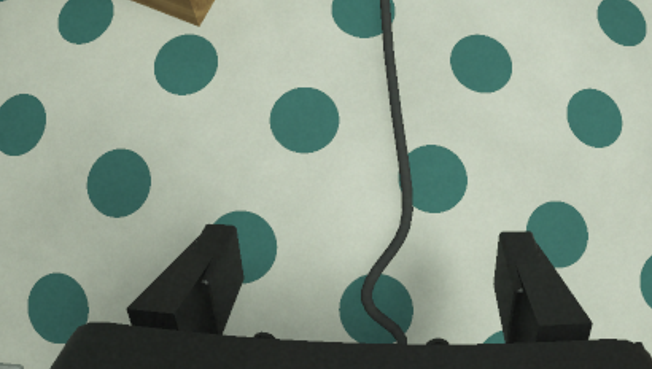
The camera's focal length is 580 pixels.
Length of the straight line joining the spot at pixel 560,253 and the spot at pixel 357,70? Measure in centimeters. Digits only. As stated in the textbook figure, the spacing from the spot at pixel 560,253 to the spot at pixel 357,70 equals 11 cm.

11

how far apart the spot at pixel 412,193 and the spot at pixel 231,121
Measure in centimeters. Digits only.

7.6

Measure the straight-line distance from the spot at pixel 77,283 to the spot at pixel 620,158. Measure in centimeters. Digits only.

22.7

